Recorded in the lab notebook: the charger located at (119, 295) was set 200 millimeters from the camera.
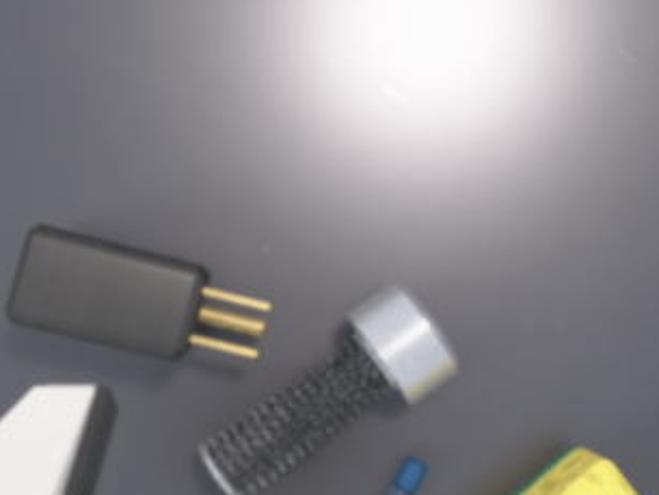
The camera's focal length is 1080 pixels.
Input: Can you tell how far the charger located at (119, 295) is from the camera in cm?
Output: 20 centimetres
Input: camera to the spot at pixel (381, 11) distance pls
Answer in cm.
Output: 23.1 centimetres
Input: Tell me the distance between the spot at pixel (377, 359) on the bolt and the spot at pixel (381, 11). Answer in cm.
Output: 7.5 centimetres
